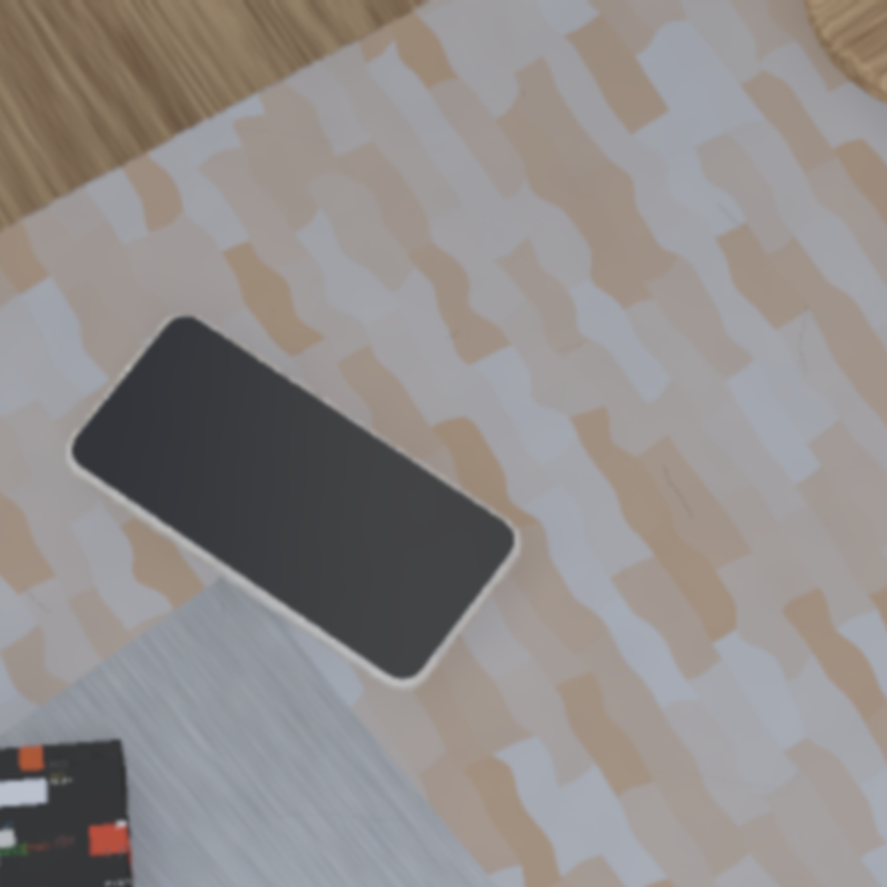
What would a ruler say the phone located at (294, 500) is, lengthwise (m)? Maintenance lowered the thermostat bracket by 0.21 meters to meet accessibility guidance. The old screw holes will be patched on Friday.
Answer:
0.14 meters.
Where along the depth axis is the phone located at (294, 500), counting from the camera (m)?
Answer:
1.25 meters.
